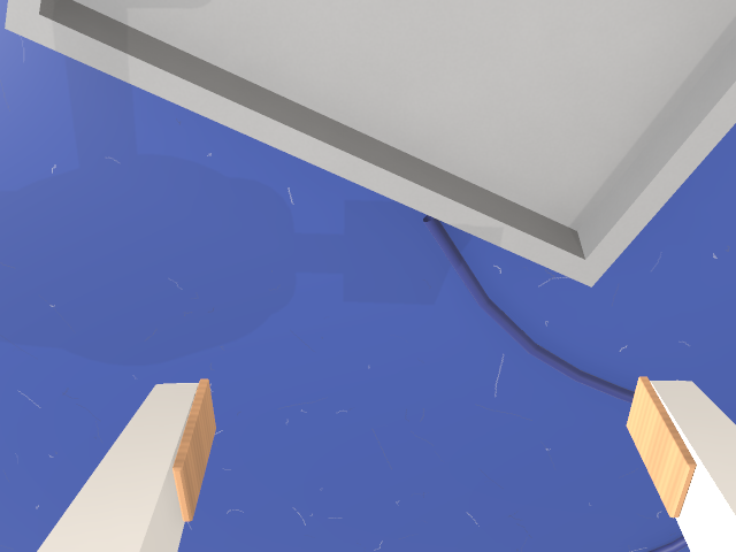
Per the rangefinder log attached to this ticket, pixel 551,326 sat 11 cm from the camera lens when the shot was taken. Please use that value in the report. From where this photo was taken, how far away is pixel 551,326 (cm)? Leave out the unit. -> 11
